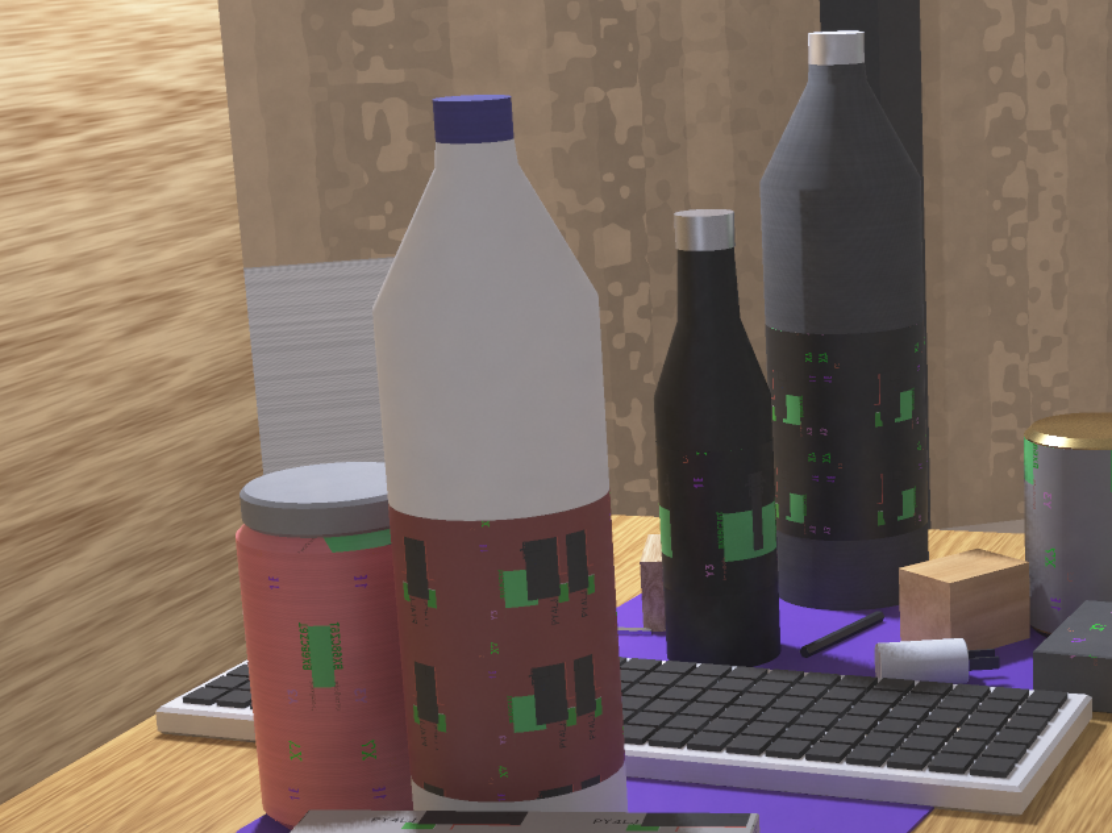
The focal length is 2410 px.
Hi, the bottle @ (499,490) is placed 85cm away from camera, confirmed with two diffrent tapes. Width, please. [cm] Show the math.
Depth = 85.0 cm (your figure)
Endpoints: (385, 462), (606, 449)
Size in the image = √((606 − 385)² + (462 − 449)²) = 221 px
Real size = depth × size in the image / focal length = 85.0 × 221 / 2410 = 7.8 cm
